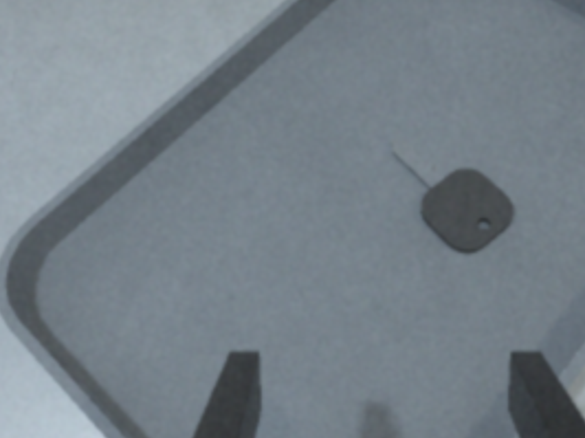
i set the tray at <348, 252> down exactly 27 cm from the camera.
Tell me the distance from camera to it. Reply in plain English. The depth is 27 cm.
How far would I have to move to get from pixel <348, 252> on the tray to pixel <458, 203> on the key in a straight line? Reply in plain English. It comes to 4.5 cm.
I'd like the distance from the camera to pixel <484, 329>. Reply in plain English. The camera is 25.1 cm from pixel <484, 329>.
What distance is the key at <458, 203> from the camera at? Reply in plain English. The camera is 26.9 cm from the key at <458, 203>.
